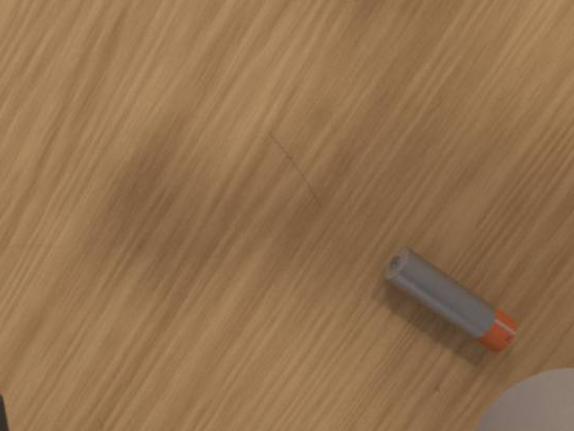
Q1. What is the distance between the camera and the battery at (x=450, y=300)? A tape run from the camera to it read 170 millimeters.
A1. 170 millimeters

